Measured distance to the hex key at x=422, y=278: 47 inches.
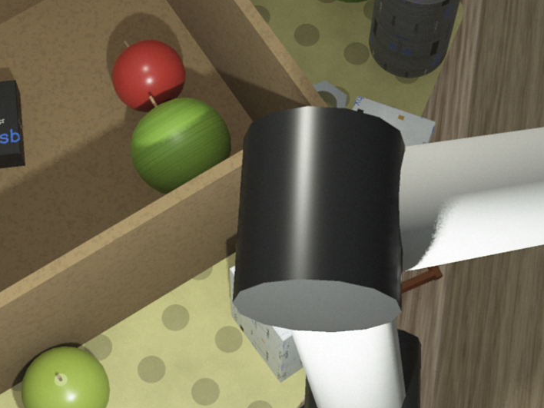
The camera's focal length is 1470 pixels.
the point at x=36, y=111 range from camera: 49 inches
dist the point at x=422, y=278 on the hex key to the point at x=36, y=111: 14 inches
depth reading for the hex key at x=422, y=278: 47 inches
